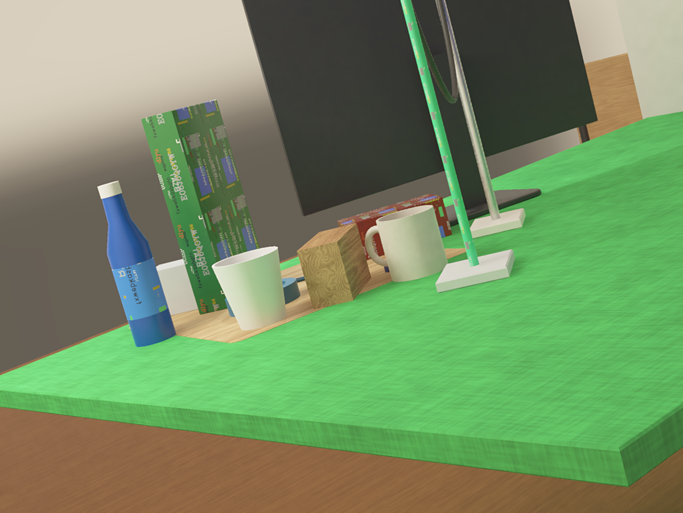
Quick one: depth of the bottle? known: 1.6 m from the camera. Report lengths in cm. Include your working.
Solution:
Depth = 160.0 cm, as given
So the depth is 160.0 cm.
